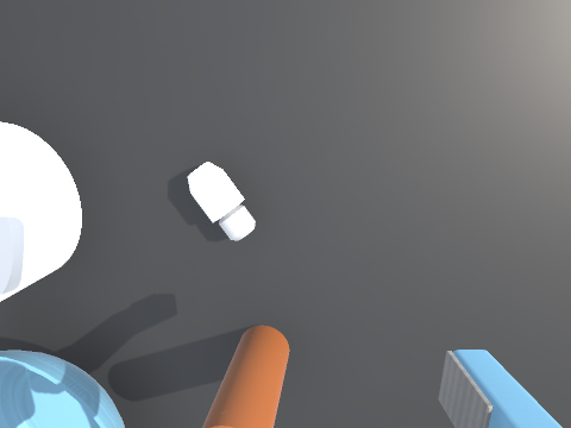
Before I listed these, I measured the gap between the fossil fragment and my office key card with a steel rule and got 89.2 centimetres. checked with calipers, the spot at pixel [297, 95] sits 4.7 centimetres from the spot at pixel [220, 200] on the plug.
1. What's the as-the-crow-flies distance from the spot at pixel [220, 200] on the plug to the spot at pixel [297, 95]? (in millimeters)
47 millimetres
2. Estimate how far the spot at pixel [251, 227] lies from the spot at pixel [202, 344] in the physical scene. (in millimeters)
67 millimetres
